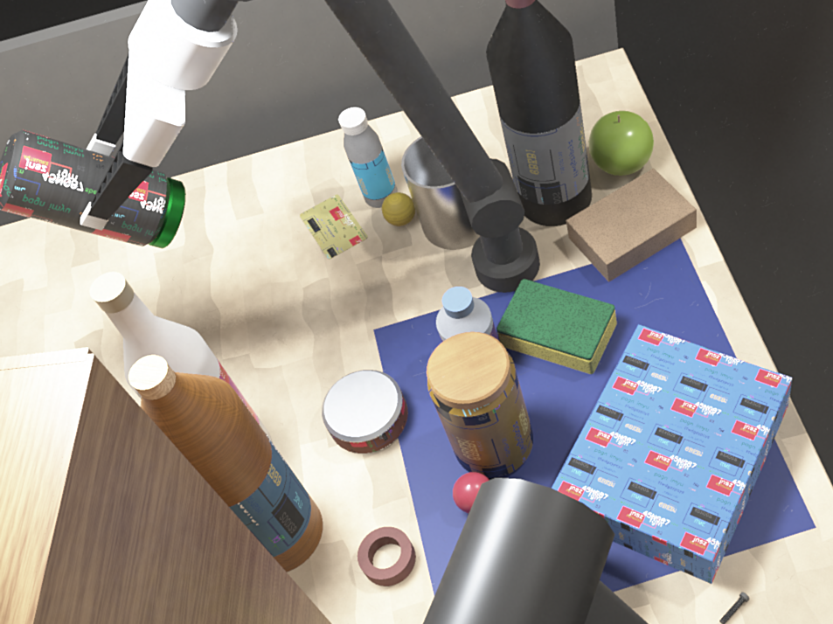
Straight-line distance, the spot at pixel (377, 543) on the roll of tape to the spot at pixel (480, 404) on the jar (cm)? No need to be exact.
19 centimetres
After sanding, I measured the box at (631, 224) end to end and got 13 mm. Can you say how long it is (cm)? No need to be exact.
About 13 centimetres, going by the photo. Is 13 mm a typo?
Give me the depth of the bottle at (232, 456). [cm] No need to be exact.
87 centimetres
